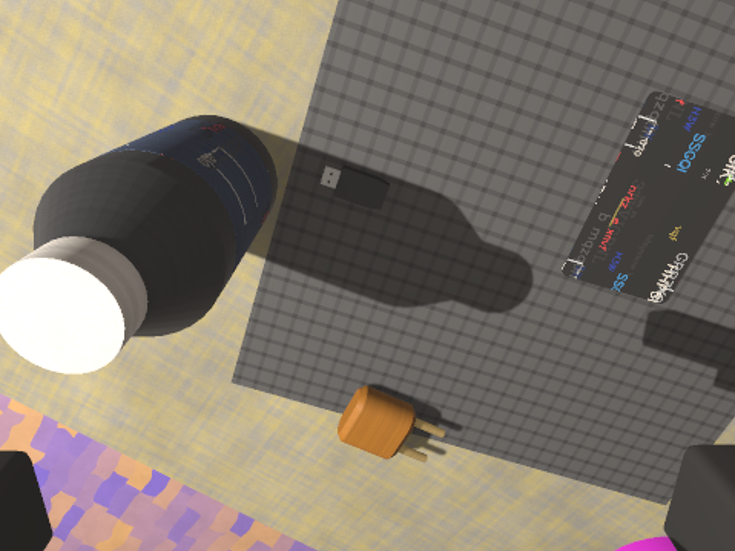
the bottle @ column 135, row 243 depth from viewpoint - 13.1 centimetres.
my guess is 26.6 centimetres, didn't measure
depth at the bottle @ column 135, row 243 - 13.1 centimetres.
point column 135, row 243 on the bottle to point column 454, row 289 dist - 15.7 centimetres.
